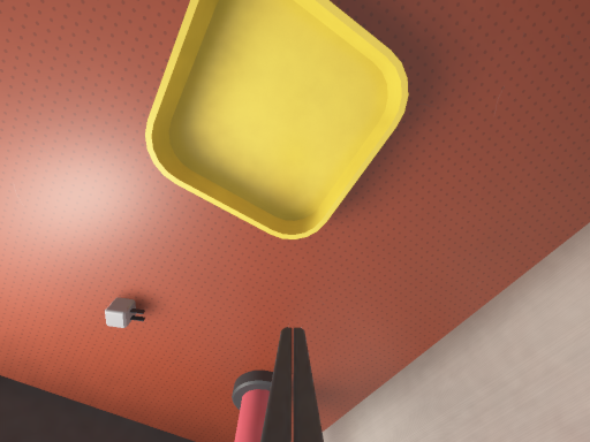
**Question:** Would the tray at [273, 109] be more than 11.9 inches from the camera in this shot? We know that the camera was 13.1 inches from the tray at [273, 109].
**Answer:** Yes

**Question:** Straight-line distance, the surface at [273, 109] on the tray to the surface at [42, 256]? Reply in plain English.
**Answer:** I get 17.5 inches.

